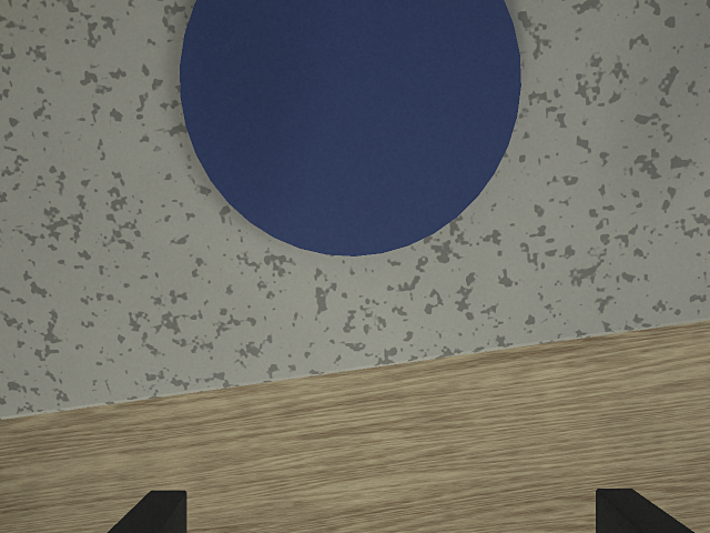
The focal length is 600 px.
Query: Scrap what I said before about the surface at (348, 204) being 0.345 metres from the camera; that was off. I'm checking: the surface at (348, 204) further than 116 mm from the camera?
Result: yes
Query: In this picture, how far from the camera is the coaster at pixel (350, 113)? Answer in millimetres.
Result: 171
